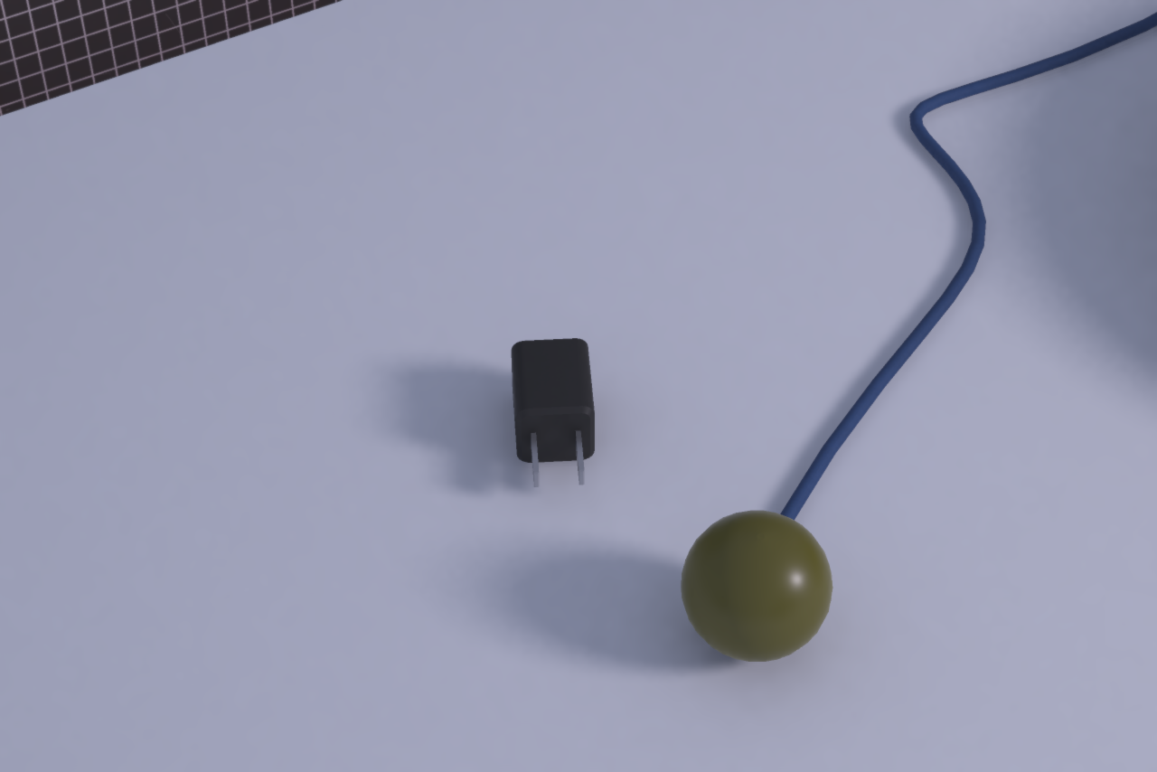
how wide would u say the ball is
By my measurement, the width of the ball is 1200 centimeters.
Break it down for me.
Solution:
1200 centimeters can't be right, so I'll go by the picture.
Distance ≈ 58.7 cm
Edges: (681, 585), (832, 585)
Apparent size = 832 - 681 = 151 px
Focal length ≈ 2270 px
True size = distance · apparent size / focal length = 58.7 · 151 / 2270 = 3.9 cm
